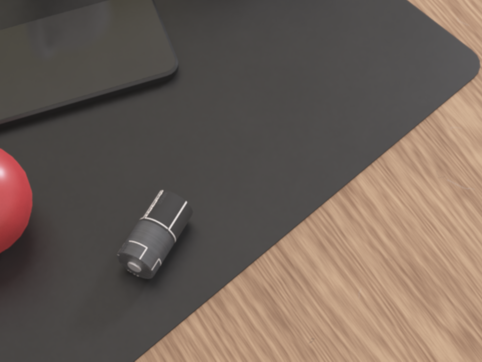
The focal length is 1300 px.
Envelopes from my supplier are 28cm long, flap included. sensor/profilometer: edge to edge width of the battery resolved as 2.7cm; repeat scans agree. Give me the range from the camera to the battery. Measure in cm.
83.7cm
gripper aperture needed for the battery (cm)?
2.7cm
